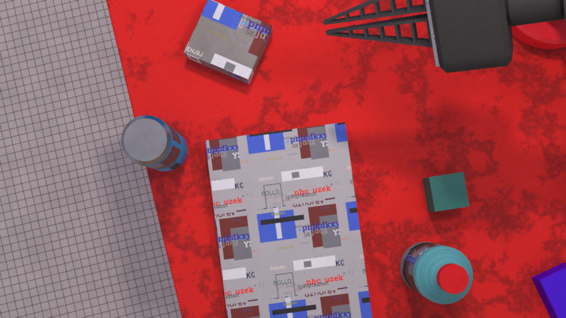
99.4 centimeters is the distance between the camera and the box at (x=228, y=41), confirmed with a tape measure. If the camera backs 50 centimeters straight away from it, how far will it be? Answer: Going by the figure you gave, it's 149.4 centimeters.
